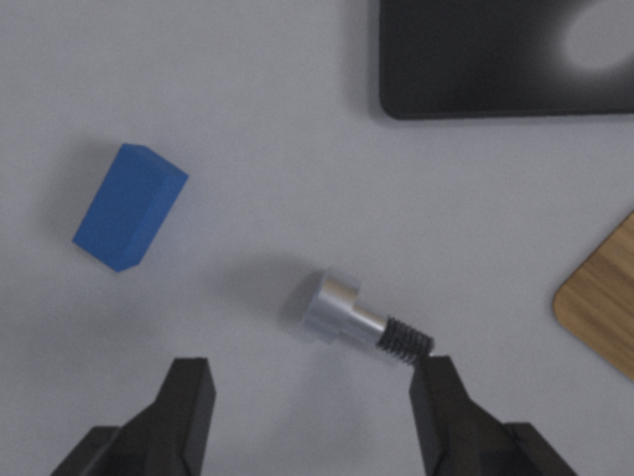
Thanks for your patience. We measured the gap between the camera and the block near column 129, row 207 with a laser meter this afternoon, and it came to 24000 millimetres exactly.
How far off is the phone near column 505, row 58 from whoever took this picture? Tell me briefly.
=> Roughly 161 millimetres from the viewpoint.
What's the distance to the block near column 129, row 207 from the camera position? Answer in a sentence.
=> 24000 millimetres can't be right. It looks like about 179 millimetres.
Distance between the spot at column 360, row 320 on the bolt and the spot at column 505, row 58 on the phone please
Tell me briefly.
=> 116 millimetres
